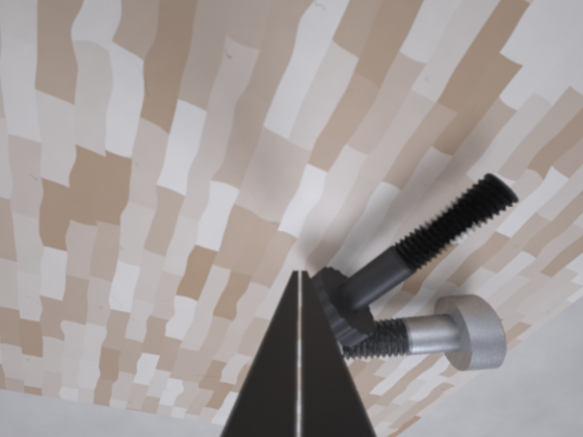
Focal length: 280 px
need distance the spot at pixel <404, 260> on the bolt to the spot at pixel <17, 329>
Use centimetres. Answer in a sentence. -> The distance from the spot at pixel <404, 260> on the bolt to the spot at pixel <17, 329> is 22.2 centimetres.
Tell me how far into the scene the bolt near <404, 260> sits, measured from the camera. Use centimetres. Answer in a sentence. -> Seen from the camera, the bolt near <404, 260> lies at a depth of 12 centimetres.
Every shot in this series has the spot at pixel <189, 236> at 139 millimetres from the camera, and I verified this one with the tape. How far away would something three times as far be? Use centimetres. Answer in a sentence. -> It works out to 41.7 centimetres.
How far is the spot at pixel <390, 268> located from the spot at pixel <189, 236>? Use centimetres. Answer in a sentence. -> The direct distance between the spot at pixel <390, 268> and the spot at pixel <189, 236> works out to 9.5 centimetres.
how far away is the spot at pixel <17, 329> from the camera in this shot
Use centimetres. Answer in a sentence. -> The camera is separated from the spot at pixel <17, 329> by 17 centimetres.
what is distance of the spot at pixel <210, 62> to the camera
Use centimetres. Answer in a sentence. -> The z-distance from the camera to the spot at pixel <210, 62> is 10.2 centimetres.
